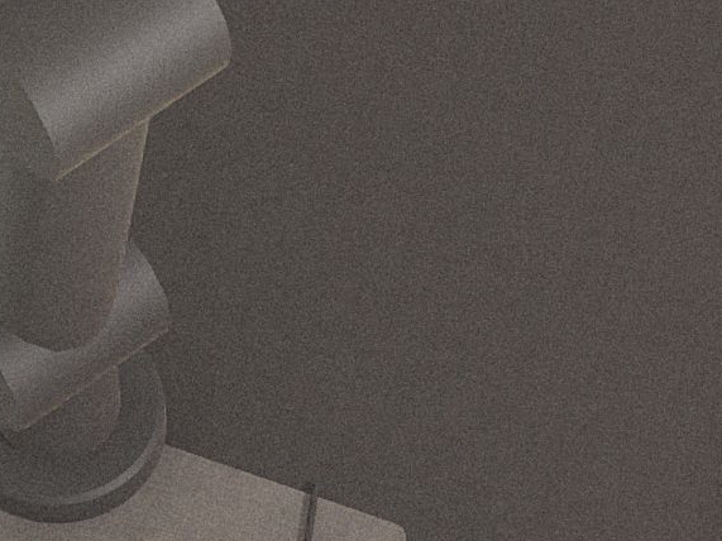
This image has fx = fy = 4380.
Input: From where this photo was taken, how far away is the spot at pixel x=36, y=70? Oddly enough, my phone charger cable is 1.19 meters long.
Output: Approx. 2.17 meters
